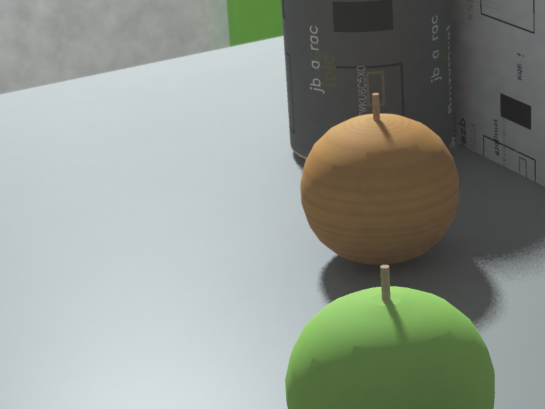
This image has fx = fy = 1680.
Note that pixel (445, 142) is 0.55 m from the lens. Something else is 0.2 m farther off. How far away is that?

0.75 m

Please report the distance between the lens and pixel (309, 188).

0.461 m

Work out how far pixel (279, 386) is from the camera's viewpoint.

0.408 m

